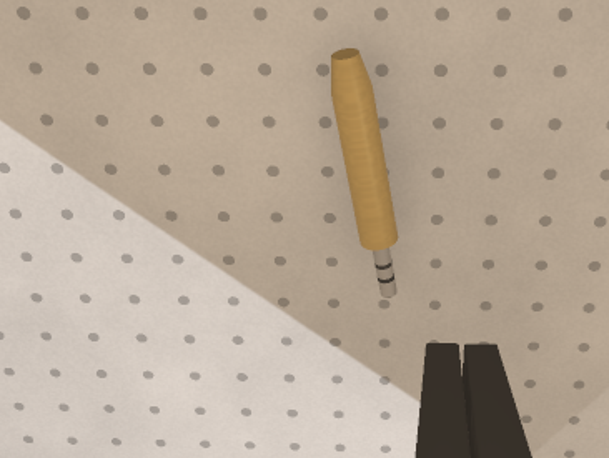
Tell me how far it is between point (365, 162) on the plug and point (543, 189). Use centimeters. Around 3.7 cm
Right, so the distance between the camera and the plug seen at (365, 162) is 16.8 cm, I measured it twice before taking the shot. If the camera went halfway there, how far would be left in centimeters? 8.4 cm
